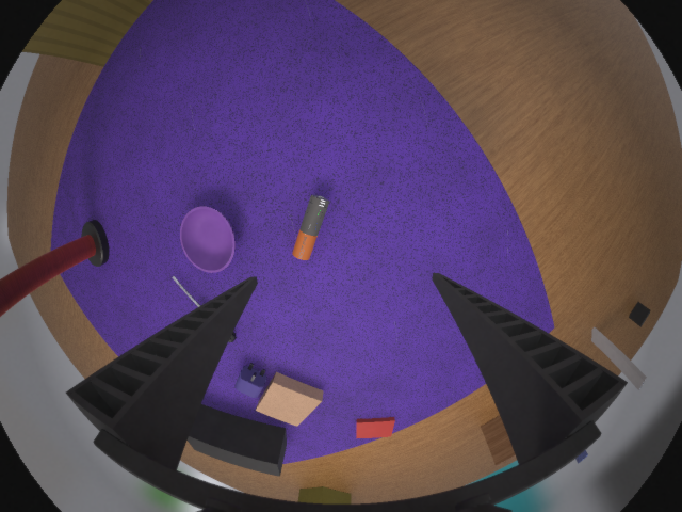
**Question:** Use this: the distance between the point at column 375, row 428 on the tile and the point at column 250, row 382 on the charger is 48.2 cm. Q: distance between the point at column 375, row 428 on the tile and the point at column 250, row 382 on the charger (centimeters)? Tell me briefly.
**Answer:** 48.2 cm

